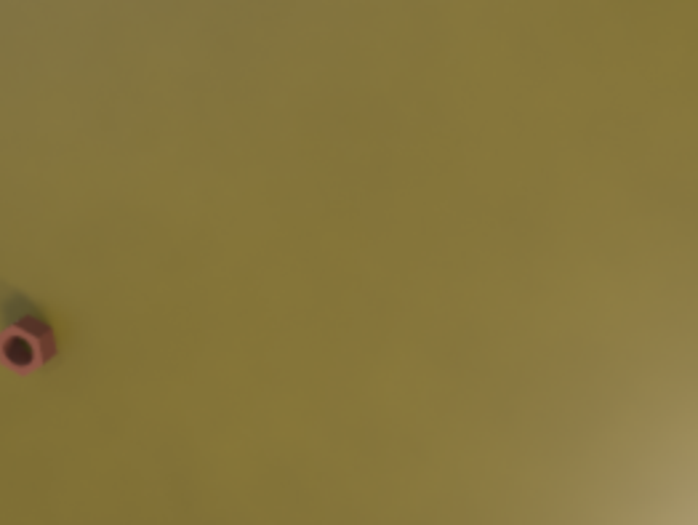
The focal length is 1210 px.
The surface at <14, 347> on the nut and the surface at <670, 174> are 17.9 centimetres apart.
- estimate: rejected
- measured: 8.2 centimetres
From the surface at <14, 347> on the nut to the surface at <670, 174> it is 8.2 centimetres.
